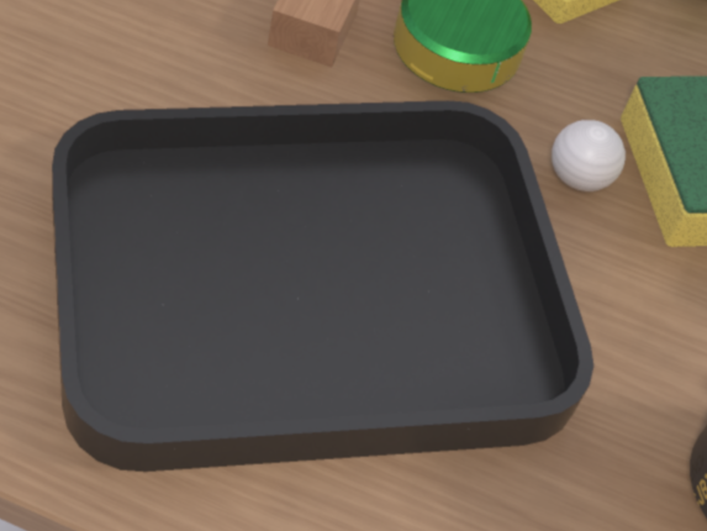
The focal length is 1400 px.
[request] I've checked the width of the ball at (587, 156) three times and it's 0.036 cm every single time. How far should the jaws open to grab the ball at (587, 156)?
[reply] I think there's been a mix-up: it looks like 4.2 cm, not 0.036 cm.
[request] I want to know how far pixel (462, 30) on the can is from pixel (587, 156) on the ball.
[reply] approximately 11.8 cm
